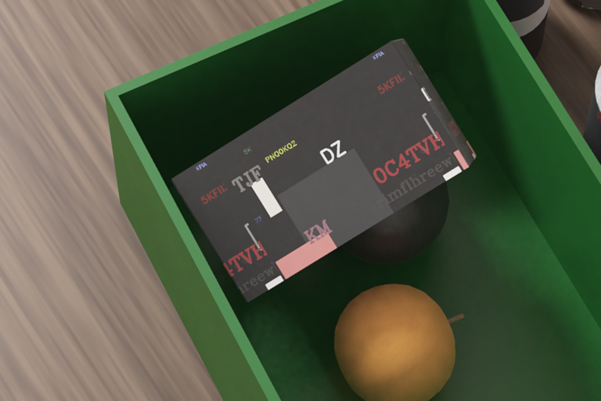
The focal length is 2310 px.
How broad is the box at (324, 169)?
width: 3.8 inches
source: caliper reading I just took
3.8 inches
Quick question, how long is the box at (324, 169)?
It's 7.3 inches long.
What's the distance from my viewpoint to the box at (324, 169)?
It's 60.3 inches away.
